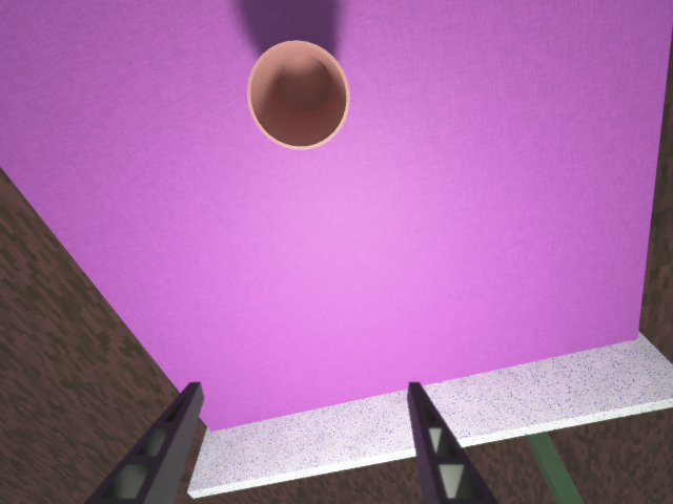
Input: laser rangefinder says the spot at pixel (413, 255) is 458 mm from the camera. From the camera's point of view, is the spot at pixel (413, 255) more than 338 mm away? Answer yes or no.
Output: yes
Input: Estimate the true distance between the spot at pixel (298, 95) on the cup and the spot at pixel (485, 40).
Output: 175 mm
